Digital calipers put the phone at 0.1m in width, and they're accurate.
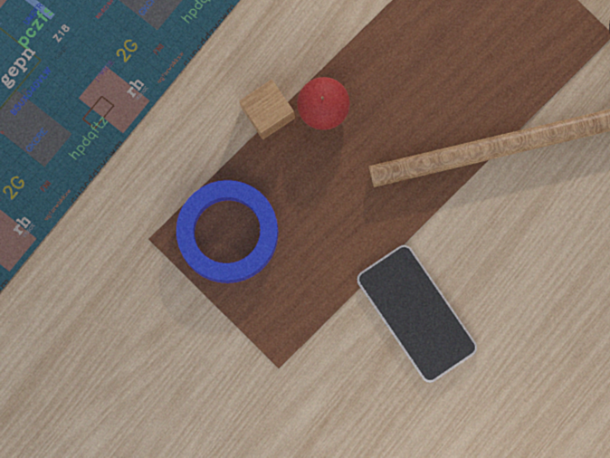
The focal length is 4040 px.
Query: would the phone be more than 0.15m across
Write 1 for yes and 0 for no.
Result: 0
